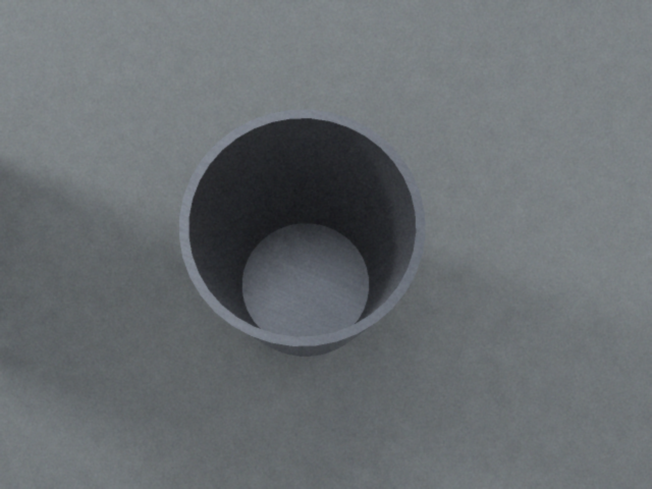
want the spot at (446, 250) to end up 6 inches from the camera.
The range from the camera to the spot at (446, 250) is 18.1 inches.
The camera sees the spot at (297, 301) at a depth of 17.7 inches.
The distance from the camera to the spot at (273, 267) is 17.9 inches.
